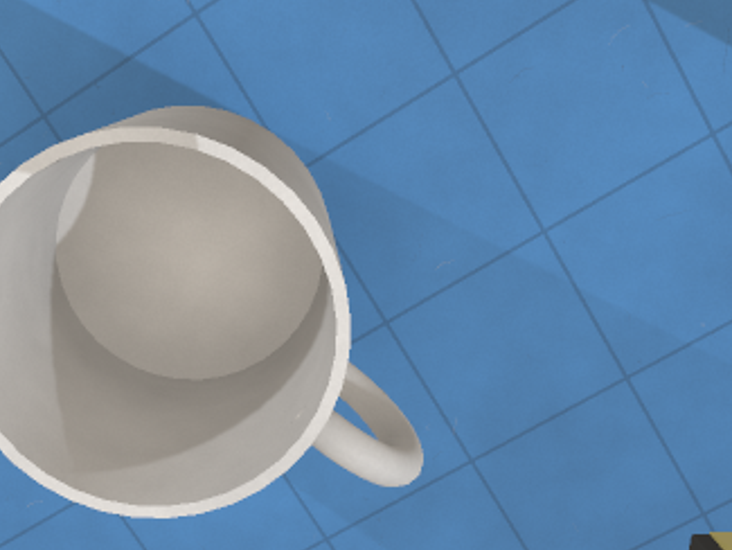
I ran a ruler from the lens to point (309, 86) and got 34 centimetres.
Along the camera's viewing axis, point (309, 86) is 34 centimetres out.
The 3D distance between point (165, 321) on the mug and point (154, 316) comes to 0.5 centimetres.
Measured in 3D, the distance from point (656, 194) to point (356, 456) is 16.5 centimetres.
